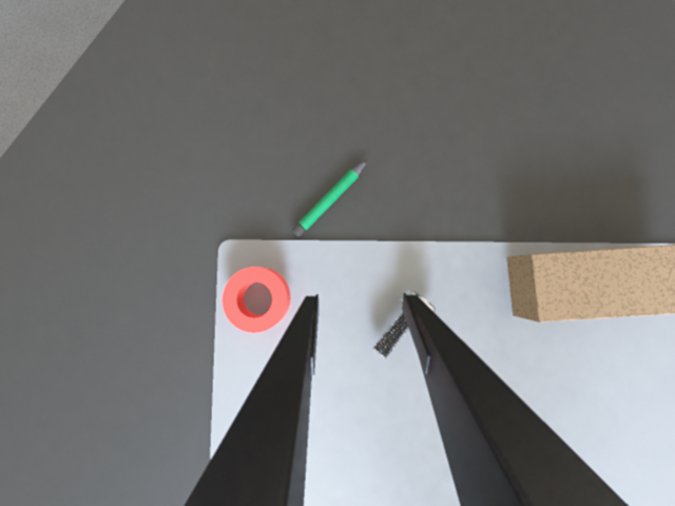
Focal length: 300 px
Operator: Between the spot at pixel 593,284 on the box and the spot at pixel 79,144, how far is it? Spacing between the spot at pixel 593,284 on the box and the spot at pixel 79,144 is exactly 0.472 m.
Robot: 0.472 m
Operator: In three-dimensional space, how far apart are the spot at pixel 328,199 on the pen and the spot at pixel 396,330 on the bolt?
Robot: 0.129 m
